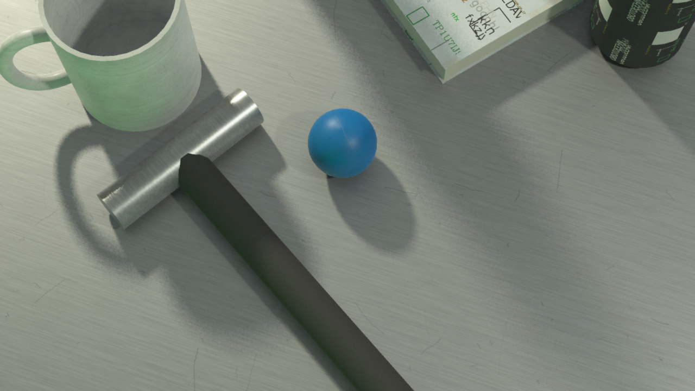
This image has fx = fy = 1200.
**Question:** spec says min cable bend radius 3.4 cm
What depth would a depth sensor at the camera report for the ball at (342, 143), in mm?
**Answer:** Looks like 715 mm.

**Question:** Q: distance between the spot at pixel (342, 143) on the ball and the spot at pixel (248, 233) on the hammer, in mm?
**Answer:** My estimate is 78 mm.

